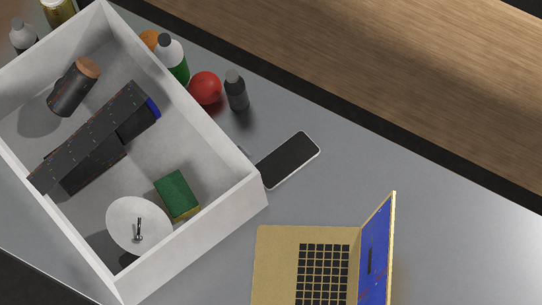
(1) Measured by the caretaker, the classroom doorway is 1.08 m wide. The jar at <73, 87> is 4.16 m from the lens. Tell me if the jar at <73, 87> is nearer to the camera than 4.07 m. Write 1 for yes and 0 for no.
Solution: 0
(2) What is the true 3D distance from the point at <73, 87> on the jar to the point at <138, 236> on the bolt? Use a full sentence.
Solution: Between the point at <73, 87> on the jar and the point at <138, 236> on the bolt, the distance is 0.42 m.
